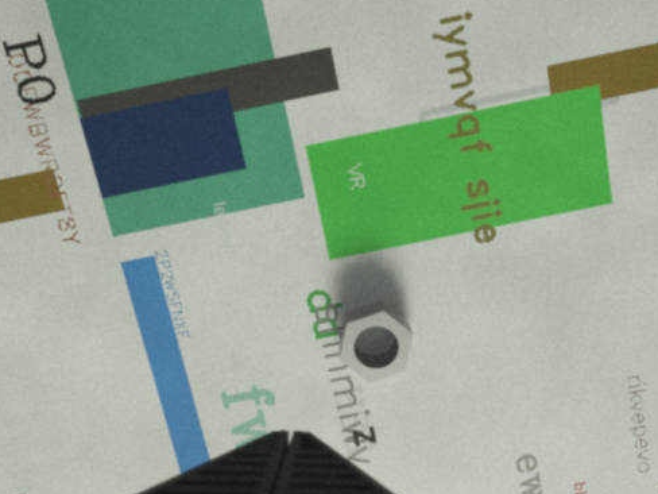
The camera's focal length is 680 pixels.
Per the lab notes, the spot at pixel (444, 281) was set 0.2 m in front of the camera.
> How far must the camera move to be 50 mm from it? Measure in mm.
Going by the figure you gave, it's 150 mm.
